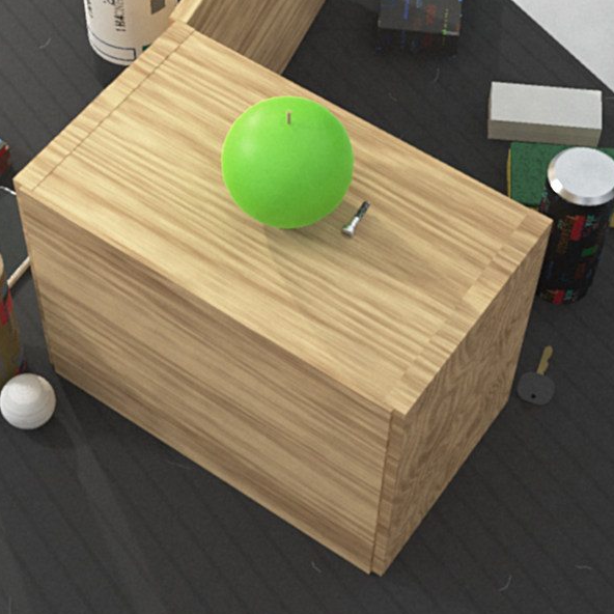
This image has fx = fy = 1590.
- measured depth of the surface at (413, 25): 53 inches
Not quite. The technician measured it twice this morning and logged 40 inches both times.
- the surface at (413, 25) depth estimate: 40 inches
